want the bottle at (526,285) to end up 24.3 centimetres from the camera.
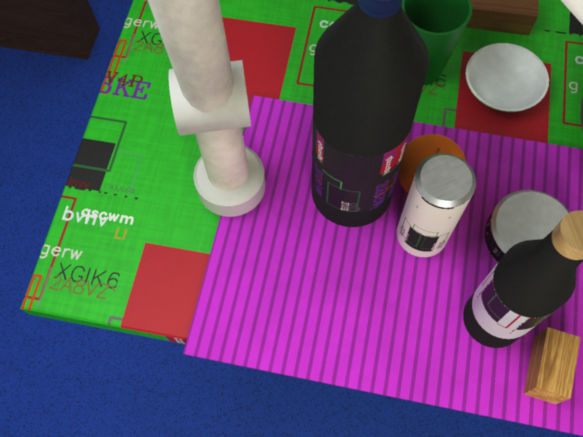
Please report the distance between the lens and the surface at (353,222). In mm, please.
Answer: Its depth is about 687 mm.
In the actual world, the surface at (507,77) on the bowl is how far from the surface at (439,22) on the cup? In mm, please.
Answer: About 106 mm.
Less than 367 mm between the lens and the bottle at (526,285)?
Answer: Nope.
